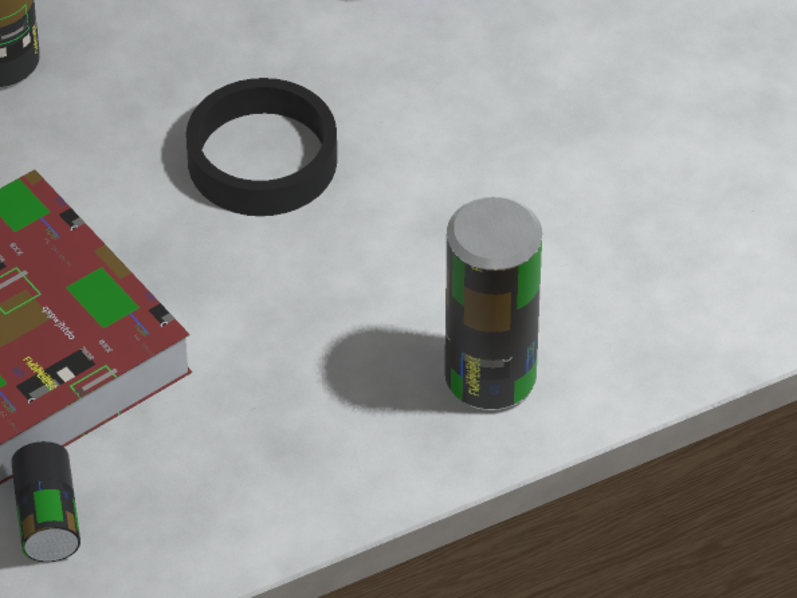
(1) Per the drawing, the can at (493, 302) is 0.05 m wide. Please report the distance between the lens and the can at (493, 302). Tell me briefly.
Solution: The z-distance from the camera to the can at (493, 302) is 2.08 m.
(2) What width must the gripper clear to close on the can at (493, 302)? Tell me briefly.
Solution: The can at (493, 302) measures 0.05 m across.
